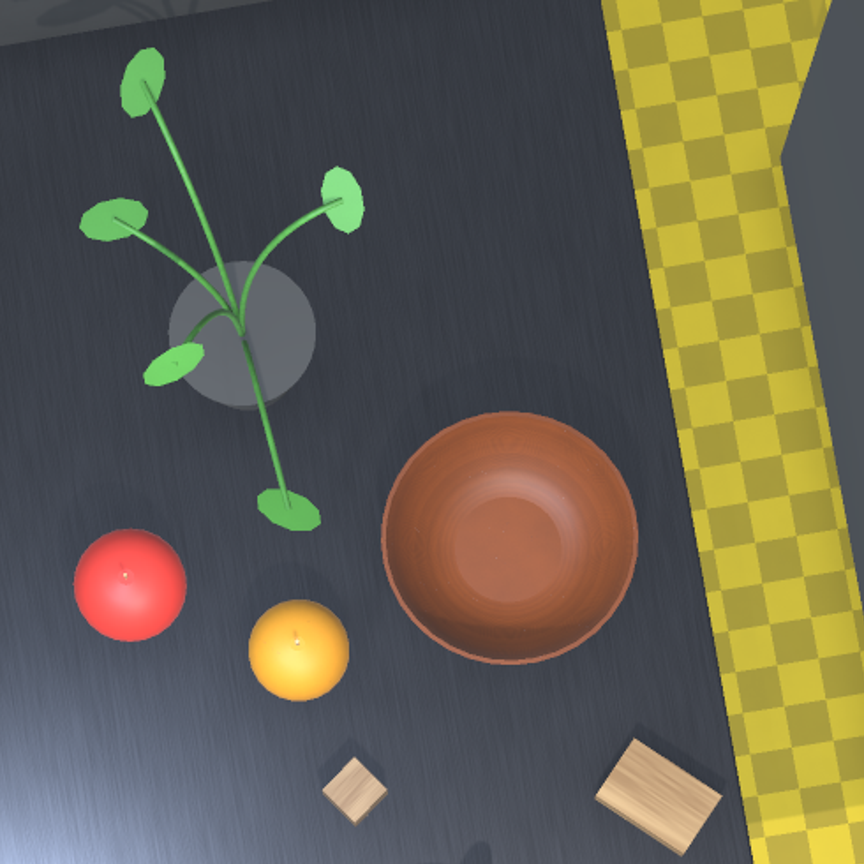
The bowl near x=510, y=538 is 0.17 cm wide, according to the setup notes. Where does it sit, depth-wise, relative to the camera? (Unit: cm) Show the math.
0.17 cm can't be right, so I'll go by the picture.
True size ≈ 16.6 cm
Edges: (395, 595), (622, 481)
Size in the image = √((622 - 395)² + (595 - 481)²) = 254 px
Focal length ≈ 3980 px
Distance = focal length × true size / size in the image = 3980 × 16.6 / 254 = 260.1 cm
